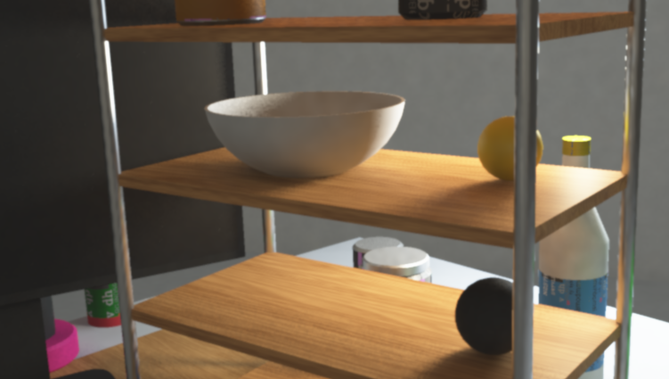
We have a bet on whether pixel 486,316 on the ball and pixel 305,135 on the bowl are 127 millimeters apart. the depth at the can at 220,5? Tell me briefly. The can at 220,5 is at a depth of 765 millimeters.
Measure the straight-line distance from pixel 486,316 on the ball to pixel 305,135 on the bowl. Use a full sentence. The vector from pixel 486,316 on the ball to pixel 305,135 on the bowl has a length of 217 millimeters.
